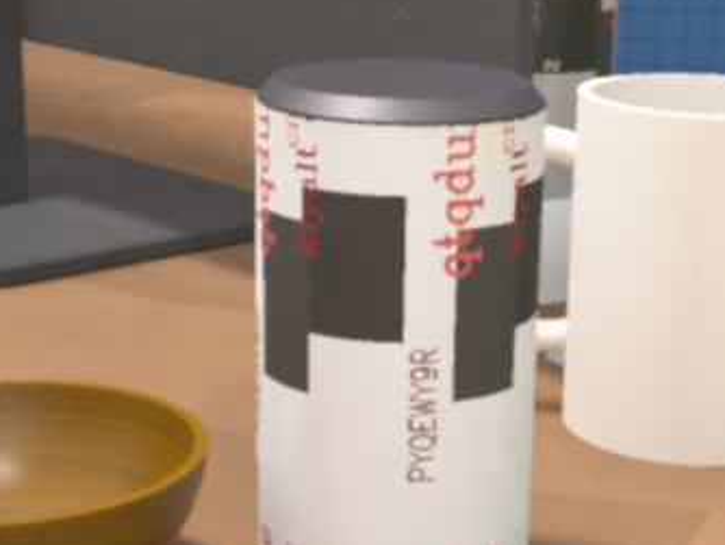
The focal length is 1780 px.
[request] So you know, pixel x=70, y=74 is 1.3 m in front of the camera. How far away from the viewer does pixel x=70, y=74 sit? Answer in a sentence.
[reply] The depth is 1.3 m.
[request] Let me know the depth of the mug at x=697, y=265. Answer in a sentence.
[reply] It's 0.55 m away.
